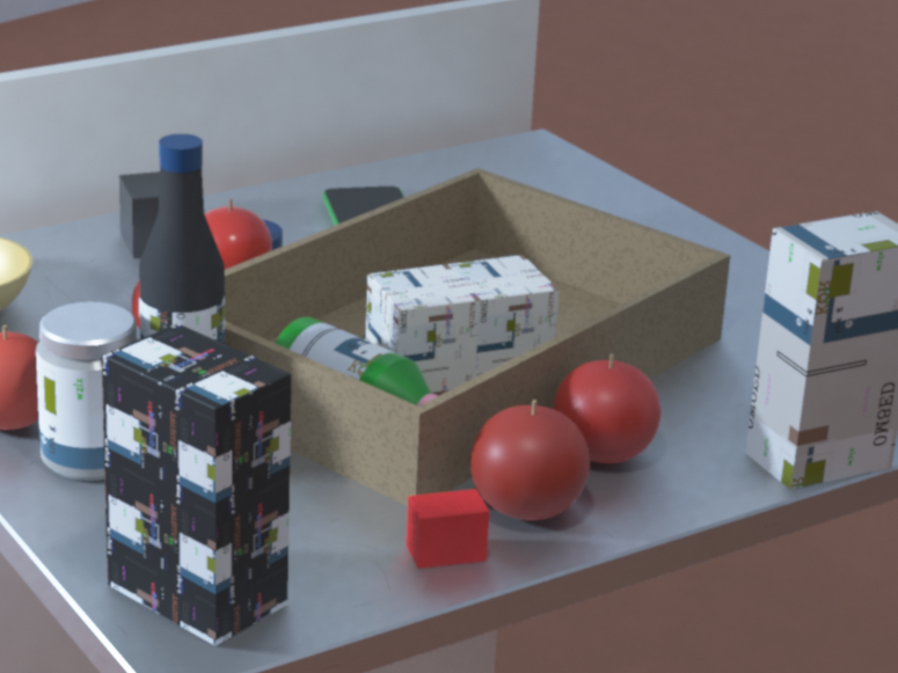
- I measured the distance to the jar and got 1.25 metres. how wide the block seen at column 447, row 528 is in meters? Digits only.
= 0.05
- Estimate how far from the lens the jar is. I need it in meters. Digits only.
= 1.25
